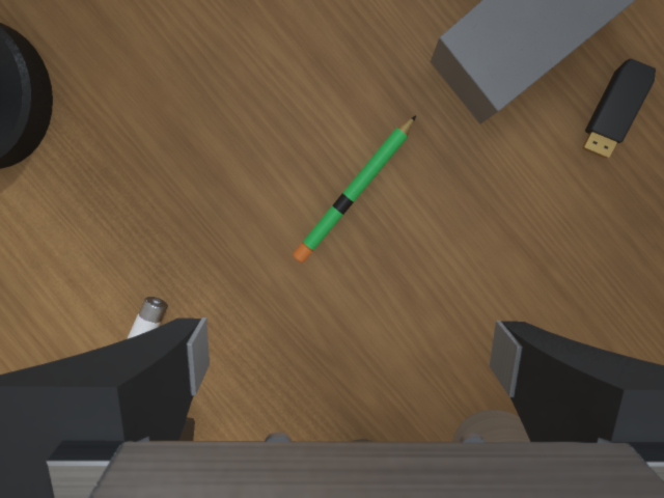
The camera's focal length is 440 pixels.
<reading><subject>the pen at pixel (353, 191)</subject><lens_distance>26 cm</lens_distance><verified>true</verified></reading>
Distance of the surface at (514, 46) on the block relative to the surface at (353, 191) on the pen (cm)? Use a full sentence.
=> As the crow flies, the surface at (353, 191) on the pen to the surface at (514, 46) on the block is 10.9 cm.
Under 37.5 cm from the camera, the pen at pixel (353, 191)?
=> Yes
